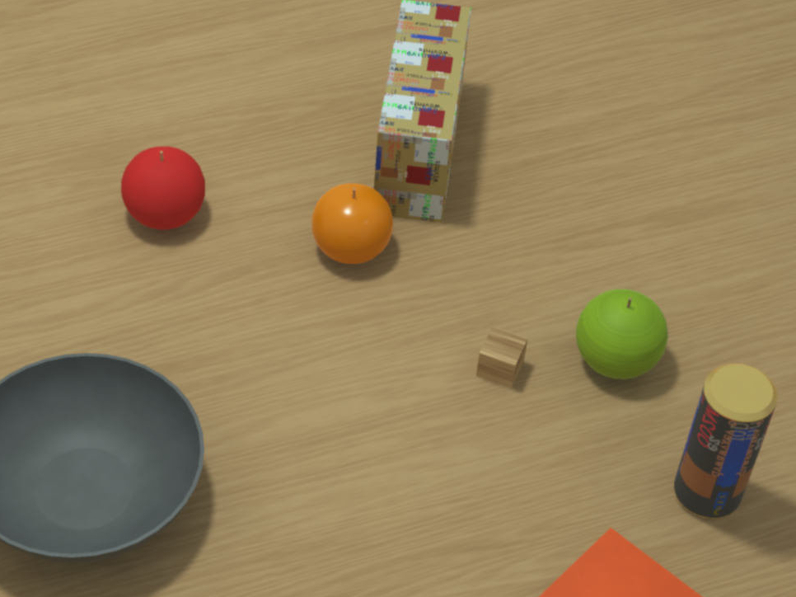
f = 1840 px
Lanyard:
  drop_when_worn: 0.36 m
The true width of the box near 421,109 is 0.06 m.
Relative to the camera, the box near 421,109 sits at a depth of 1.56 m.
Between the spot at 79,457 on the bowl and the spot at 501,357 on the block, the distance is 0.35 m.
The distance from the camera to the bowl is 1.45 m.
